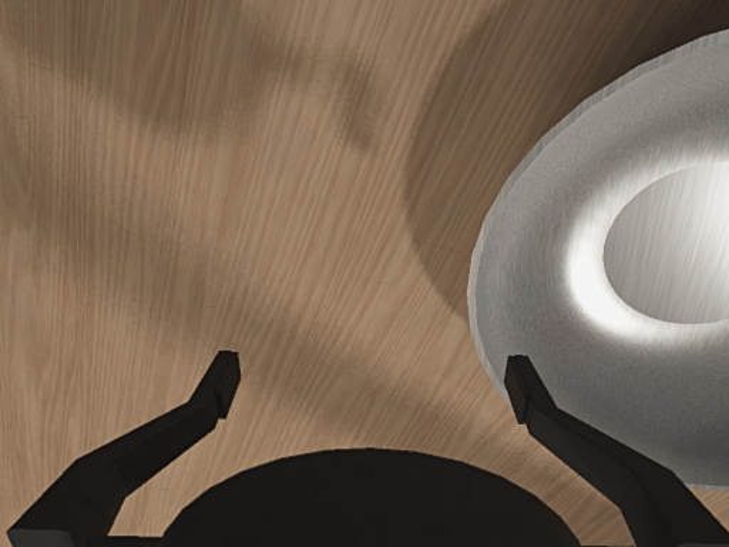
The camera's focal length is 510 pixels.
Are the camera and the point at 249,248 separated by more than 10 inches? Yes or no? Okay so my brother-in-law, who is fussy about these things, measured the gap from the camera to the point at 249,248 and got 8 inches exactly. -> No.
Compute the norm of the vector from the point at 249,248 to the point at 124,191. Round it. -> 2 inches.
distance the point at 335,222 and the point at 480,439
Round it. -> 5 inches.
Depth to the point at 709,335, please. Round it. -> 7 inches.
